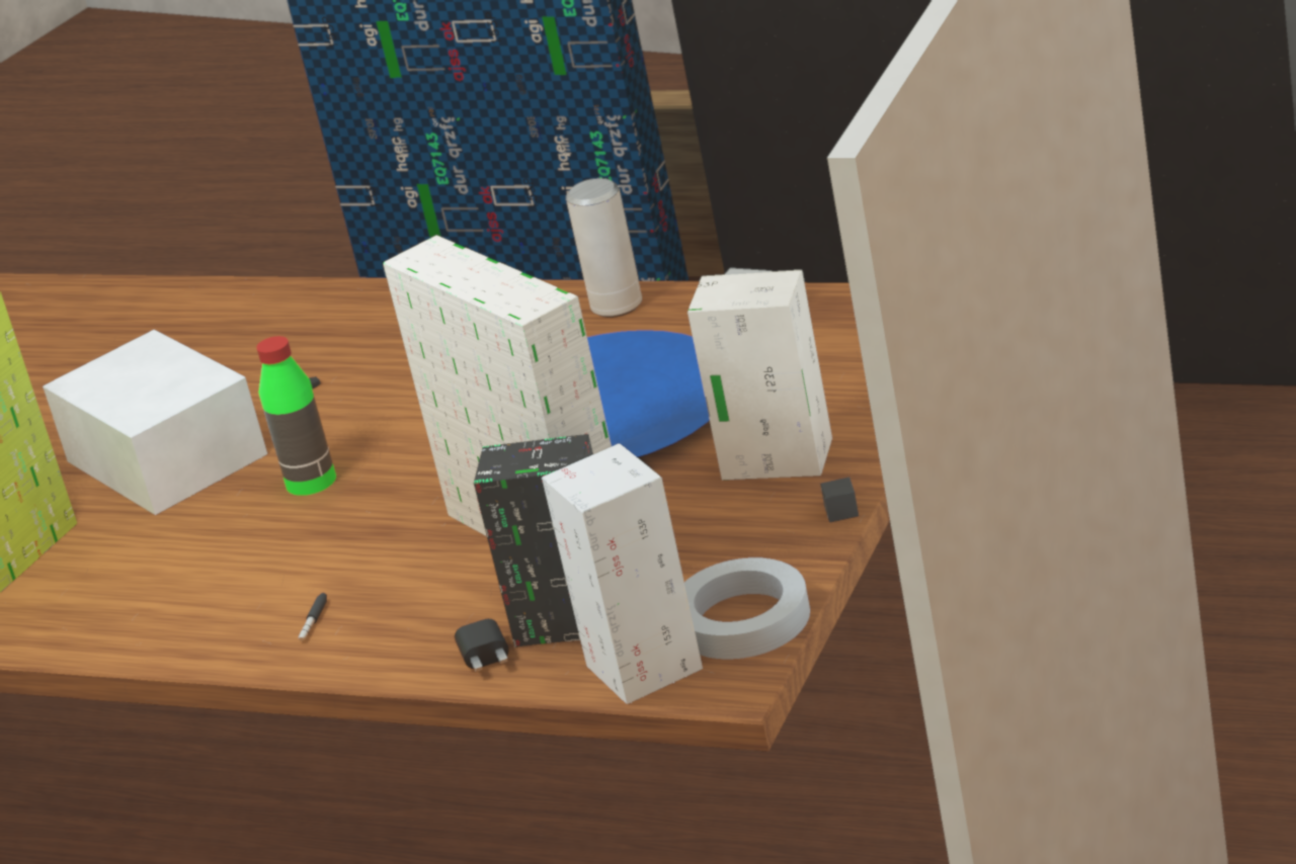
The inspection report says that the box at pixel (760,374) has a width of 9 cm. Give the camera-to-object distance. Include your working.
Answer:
Actual span = 9.0 cm (from the question)
Opposite edges: (703, 386), (818, 365)
Span in the image = √((818 - 703)² + (386 - 365)²) = 117 px
Focal length ≈ 3030 px
Depth = focal length × actual span / span in the image = 3030 × 9.0 / 117 = 233.1 cm
